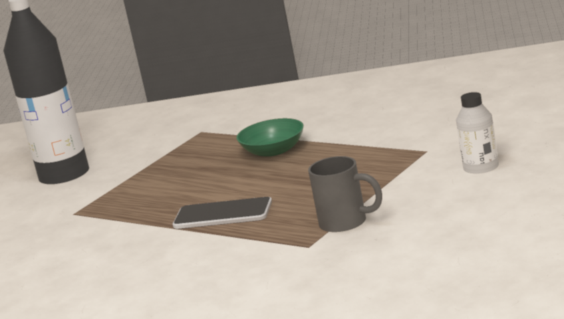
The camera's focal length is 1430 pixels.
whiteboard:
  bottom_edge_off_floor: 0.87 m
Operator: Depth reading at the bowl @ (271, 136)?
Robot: Roughly 2.37 m from the viewpoint.
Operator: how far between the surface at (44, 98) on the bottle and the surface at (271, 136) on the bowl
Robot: approx 0.38 m
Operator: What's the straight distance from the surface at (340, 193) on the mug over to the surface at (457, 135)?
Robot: My estimate is 0.34 m.
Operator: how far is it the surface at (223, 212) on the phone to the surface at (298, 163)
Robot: Around 0.2 m, point to point.
